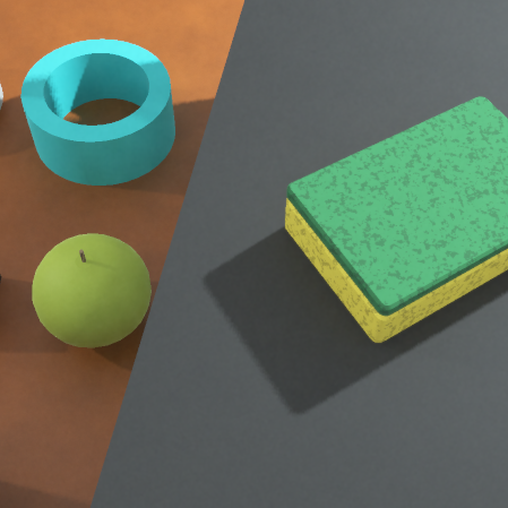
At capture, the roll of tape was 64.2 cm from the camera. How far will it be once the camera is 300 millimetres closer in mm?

342 millimetres

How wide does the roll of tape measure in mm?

103 millimetres

